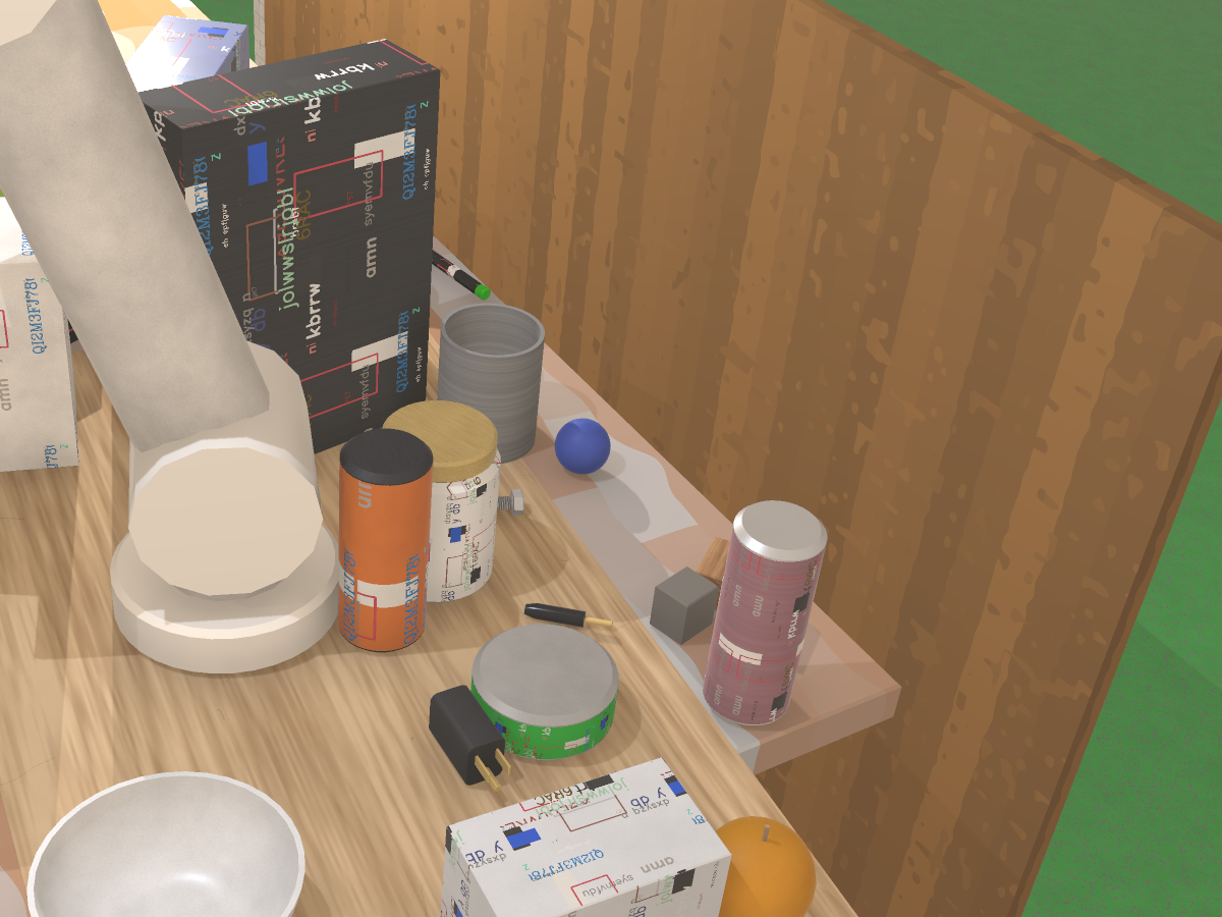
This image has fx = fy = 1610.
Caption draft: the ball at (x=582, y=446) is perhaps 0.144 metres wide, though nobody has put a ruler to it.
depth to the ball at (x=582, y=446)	1.119 metres
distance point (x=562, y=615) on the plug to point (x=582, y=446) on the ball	0.156 metres
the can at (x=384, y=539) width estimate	0.051 metres
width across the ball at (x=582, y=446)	0.038 metres
